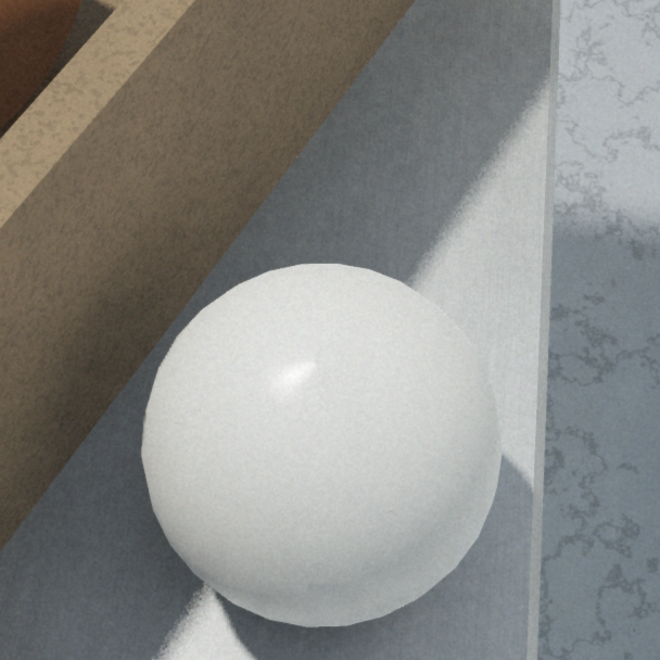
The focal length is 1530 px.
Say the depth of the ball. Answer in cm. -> 21.4
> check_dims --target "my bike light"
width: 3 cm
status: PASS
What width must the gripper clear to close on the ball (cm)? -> 5.4
